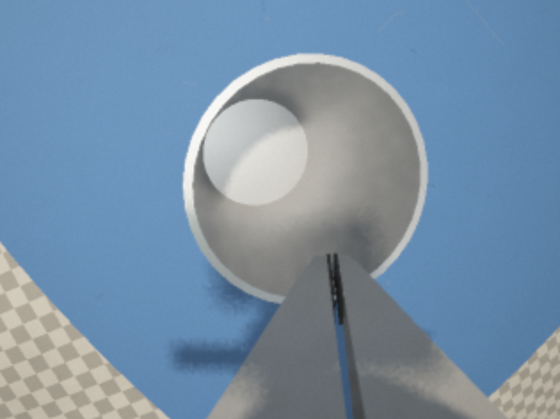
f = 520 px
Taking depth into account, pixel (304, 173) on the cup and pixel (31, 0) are 17.7 centimeters apart.
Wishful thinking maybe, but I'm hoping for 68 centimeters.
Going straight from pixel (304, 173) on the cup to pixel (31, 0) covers 17.7 centimeters.
